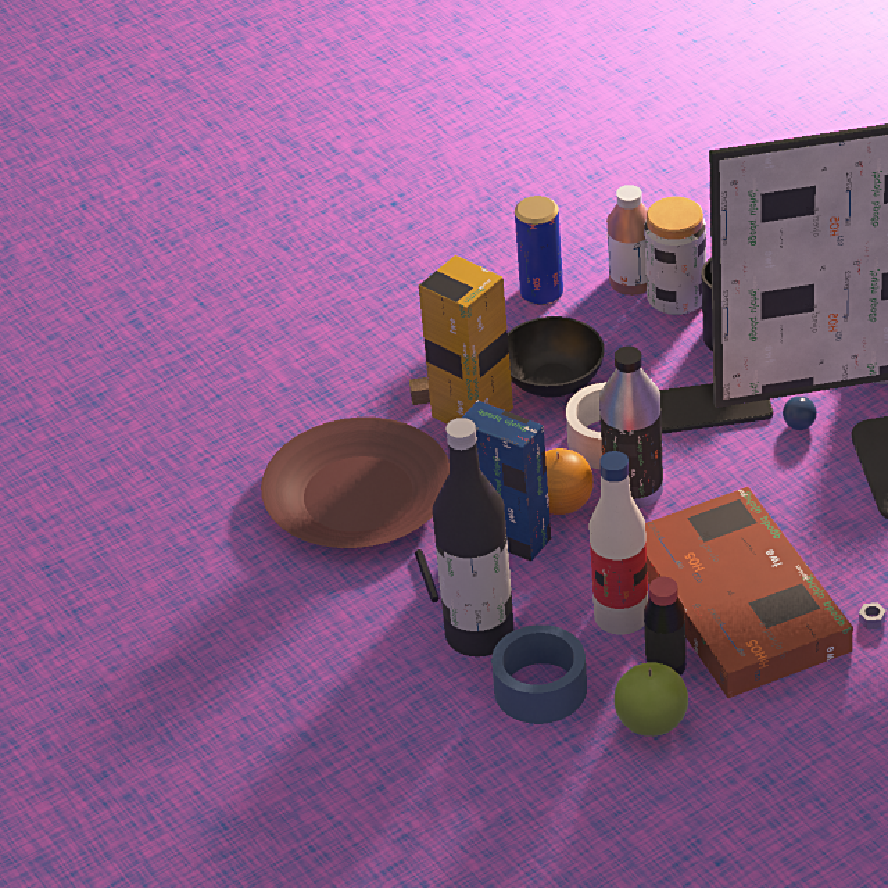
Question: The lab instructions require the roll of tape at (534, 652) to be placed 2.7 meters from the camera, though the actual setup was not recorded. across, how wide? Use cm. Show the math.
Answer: Depth ≈ 333.0 cm
Edges: (492, 678), (586, 670)
Apparent size = √((586 - 492)² + (678 - 670)²) = 94 px
Focal length ≈ 3160 px
Physical size = depth × apparent size / focal length = 333.0 × 94 / 3160 = 9.9 cm
